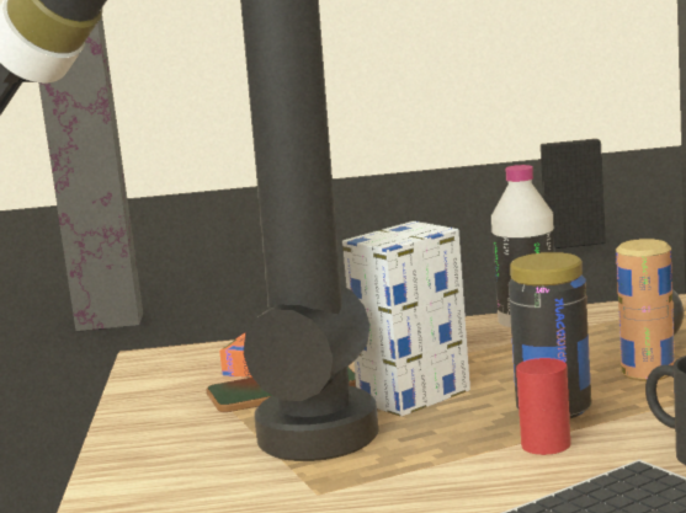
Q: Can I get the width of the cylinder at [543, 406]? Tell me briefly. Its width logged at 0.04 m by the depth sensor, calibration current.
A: The stated value is 0.04 m.
